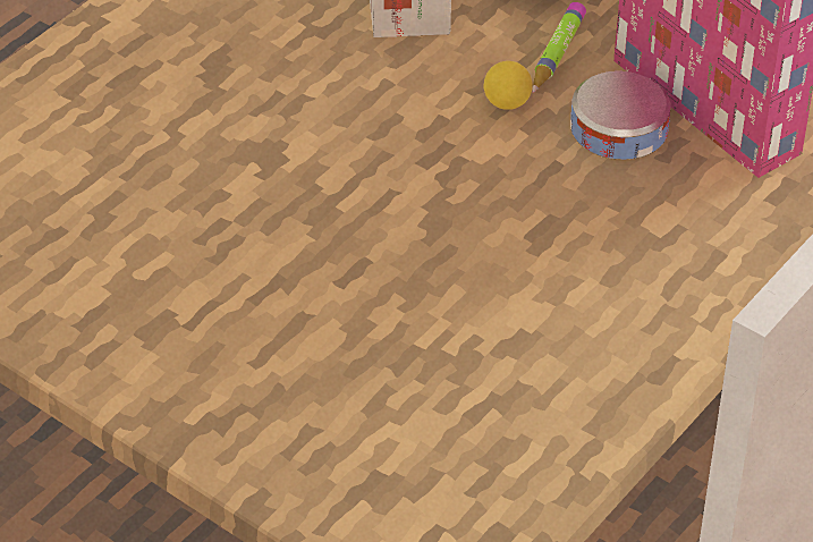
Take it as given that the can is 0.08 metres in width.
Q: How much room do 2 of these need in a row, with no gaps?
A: That would be 0.16 metres.
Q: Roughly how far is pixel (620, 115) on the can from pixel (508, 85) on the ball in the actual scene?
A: 0.1 metres
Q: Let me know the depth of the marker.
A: 2.04 metres.
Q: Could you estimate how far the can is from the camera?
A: 1.94 metres.
